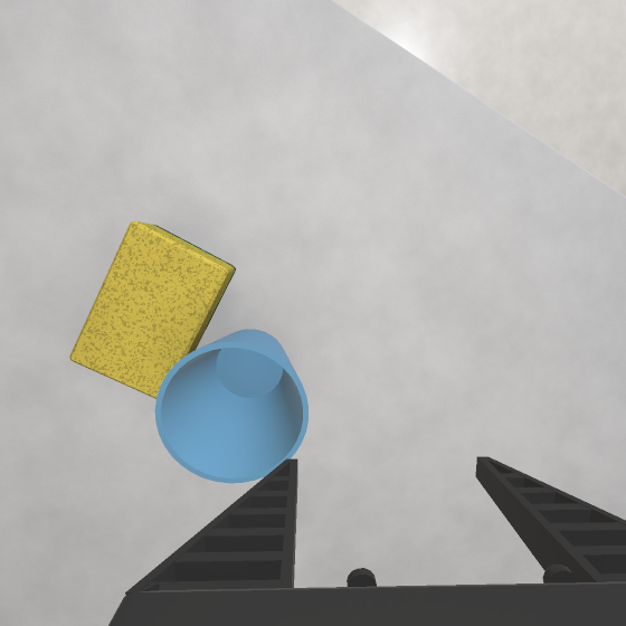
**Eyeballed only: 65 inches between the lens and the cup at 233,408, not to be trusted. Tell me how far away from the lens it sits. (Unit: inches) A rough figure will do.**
9

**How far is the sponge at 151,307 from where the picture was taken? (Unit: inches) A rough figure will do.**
8

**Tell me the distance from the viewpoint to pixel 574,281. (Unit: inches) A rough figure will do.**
10

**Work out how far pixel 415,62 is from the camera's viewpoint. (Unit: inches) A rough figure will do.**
9

